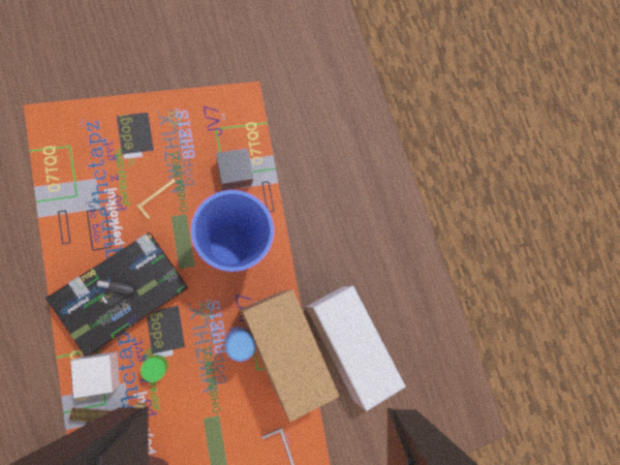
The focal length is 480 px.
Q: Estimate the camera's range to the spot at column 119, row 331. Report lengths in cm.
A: About 44.3 cm from the camera.
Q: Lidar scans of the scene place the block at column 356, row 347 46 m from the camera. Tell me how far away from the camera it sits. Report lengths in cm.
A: About 46.1 cm, going by the photo. Is 46 m a typo?
